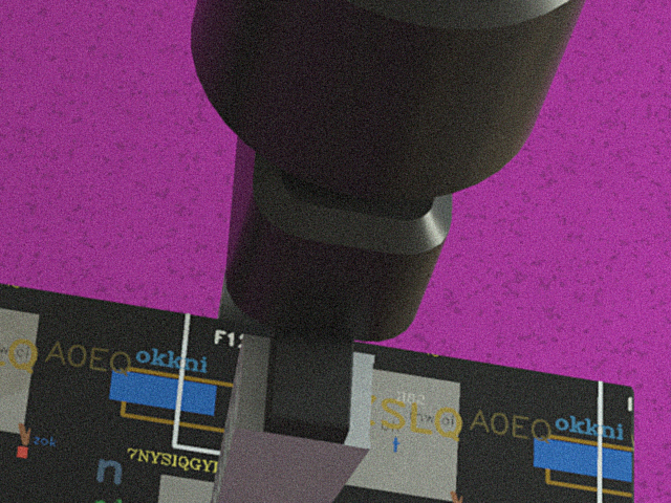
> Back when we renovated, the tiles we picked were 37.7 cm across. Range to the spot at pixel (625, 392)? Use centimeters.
65.6
